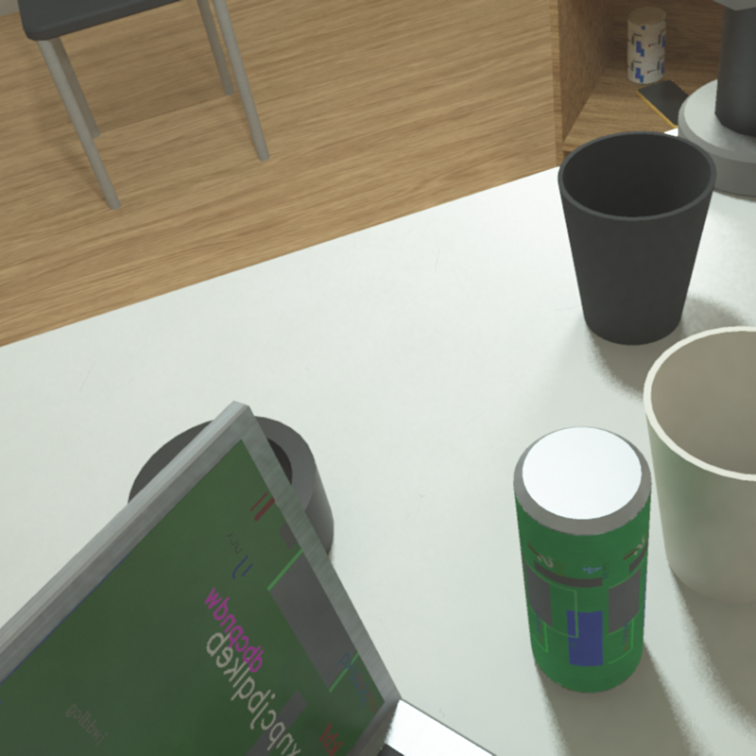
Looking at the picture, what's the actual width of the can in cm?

5cm

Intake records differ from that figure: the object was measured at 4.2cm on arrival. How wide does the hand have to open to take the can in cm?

4.2cm

